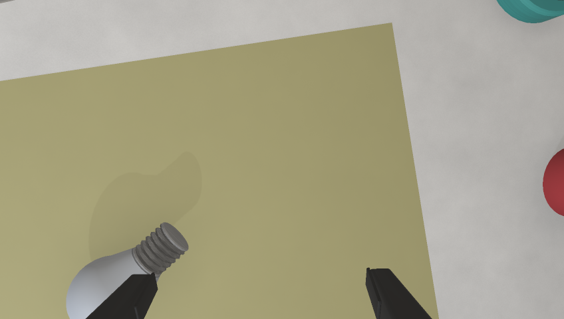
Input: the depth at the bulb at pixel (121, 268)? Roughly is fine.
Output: Depth: 0.21m.
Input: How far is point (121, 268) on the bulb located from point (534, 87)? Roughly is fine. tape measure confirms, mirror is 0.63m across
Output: Estimated: 0.36m.
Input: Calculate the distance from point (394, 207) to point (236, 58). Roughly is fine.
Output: Straight line: 0.17m.
